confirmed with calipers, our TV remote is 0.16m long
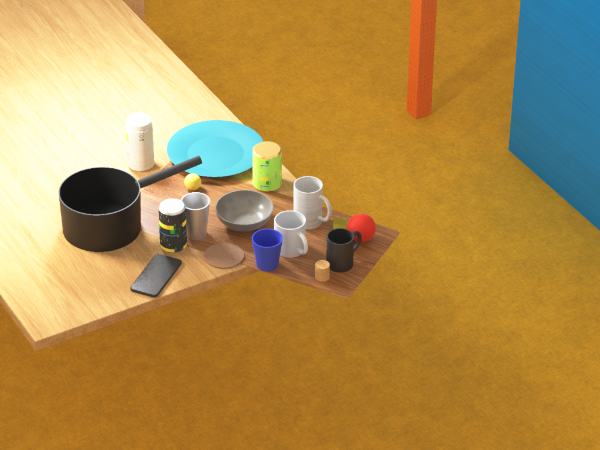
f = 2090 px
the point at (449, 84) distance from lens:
7m.
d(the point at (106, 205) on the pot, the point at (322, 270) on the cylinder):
0.6m.
